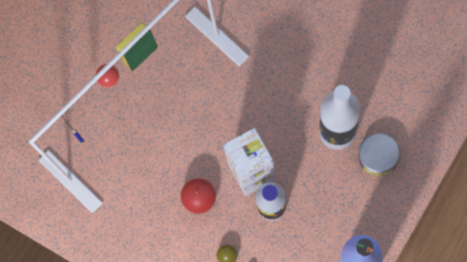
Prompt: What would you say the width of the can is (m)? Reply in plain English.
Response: About 0.08 m.

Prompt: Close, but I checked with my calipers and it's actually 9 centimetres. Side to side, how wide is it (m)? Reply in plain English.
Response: 0.09 m wide.

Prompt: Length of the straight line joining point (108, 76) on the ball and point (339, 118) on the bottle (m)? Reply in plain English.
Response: I get 0.48 m.

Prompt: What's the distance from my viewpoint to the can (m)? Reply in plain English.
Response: It's 2.61 m away.

